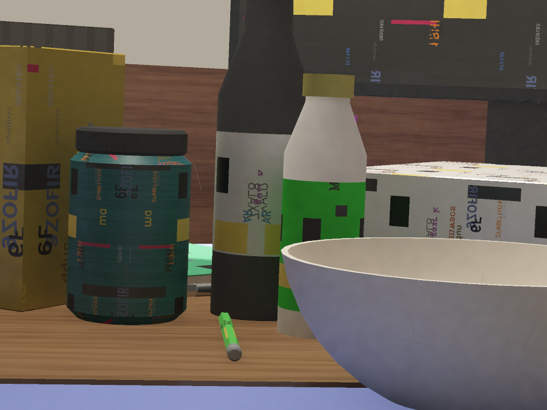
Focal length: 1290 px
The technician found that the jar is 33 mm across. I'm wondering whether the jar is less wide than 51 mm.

Yes.

